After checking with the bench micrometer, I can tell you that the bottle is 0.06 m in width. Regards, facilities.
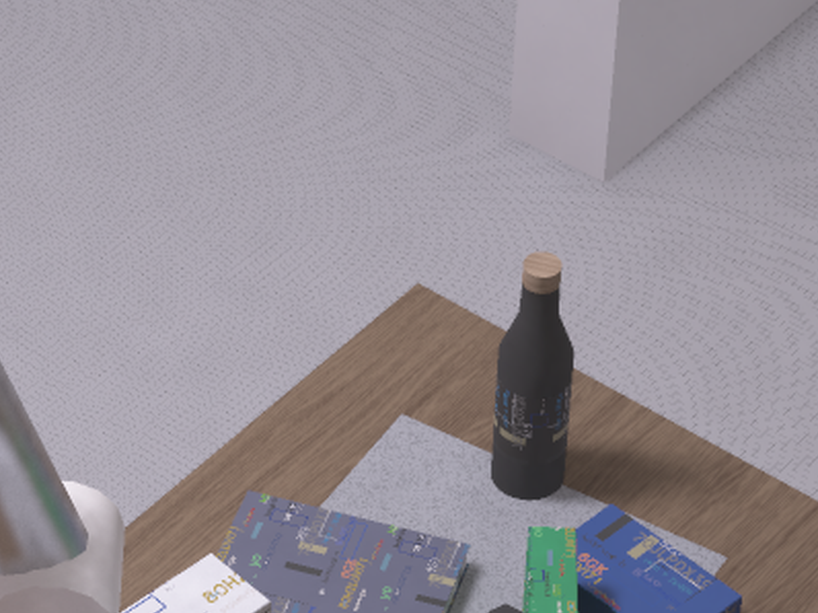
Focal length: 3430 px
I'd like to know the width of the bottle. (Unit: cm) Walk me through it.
Real size = 6.0 cm (given)
So the width is 6.0 cm.
